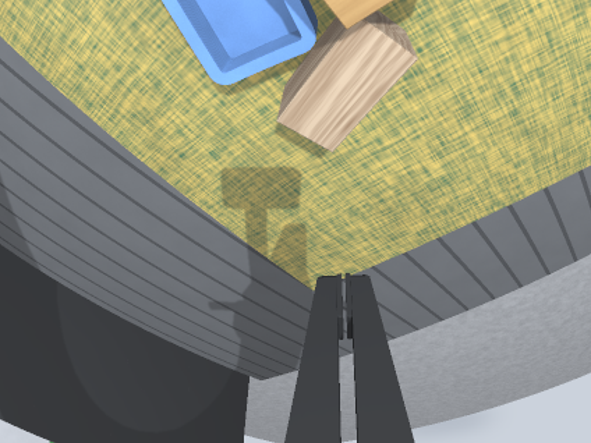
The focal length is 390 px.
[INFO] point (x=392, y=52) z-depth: 7 inches.
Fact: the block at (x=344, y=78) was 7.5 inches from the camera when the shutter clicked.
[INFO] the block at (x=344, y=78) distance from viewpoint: 7.5 inches.
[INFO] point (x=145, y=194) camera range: 13 inches.
